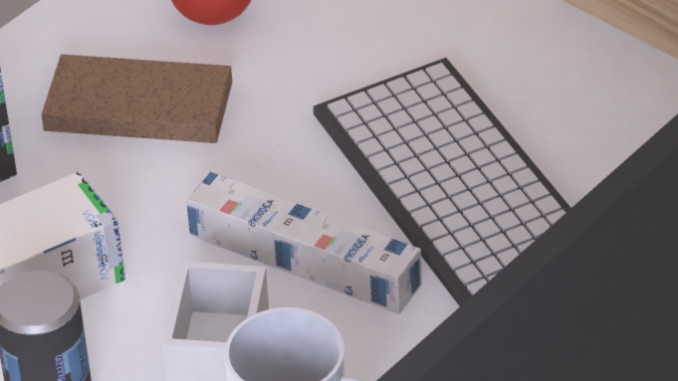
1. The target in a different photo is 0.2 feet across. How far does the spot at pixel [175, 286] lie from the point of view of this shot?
About 7.4 feet.
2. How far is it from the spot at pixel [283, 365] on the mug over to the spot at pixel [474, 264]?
About 0.7 feet.
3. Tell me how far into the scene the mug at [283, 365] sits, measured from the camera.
About 7.2 feet.
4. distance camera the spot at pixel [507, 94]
About 8.1 feet.
